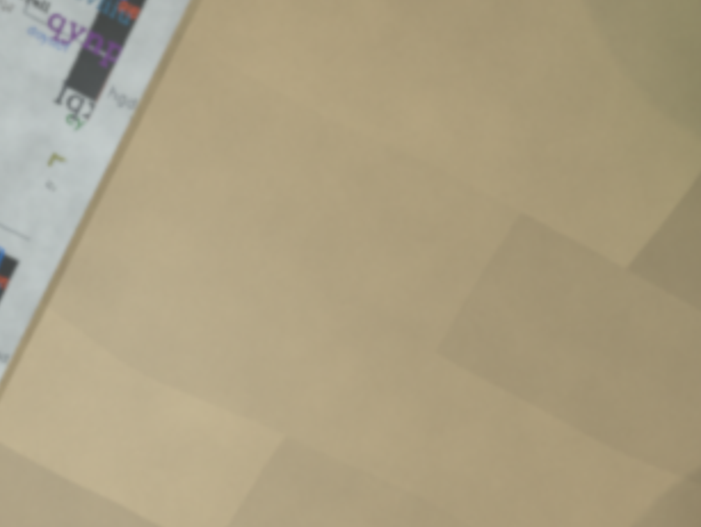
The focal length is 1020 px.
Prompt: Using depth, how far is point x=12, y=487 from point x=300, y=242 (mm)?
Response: Just about 111 millimeters.

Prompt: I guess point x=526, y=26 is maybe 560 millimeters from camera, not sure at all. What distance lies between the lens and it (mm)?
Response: Maybe 264 millimeters.

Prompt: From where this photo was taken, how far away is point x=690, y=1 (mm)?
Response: It's roughly 267 millimeters from the lens.

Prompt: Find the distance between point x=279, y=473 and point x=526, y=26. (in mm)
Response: 139 millimeters

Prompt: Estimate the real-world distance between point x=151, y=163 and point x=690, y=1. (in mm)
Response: About 139 millimeters, straight-line.

